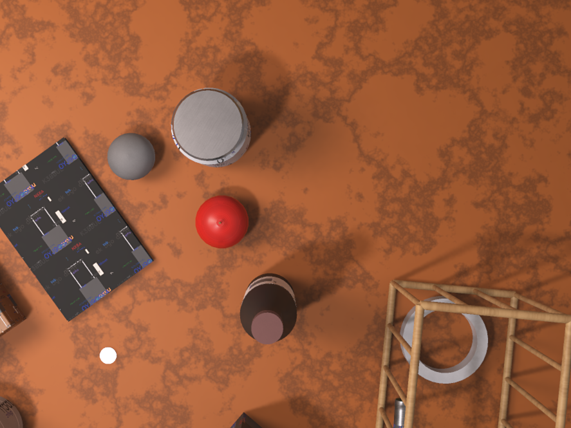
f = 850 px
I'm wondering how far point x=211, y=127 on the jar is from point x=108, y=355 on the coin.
32.6 cm
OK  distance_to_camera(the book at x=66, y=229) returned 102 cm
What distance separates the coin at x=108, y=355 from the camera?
103.3 cm
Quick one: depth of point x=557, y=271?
103.6 cm
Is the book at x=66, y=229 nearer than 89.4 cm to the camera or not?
no
